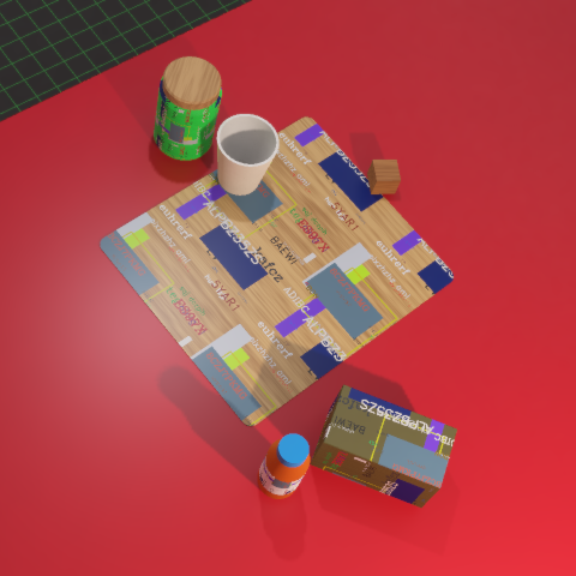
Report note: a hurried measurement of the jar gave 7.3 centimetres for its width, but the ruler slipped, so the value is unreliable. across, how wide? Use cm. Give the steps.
Depth ~ 129.0 cm
Edges: (157, 103), (218, 113)
Apparent span = sqrt((218 - 157)**2 + (113 - 103)**2) = 62 px
Focal length ~ 1170 px
Physical span = depth * apparent span / focal length = 129.0 * 62 / 1170 = 6.8 cm
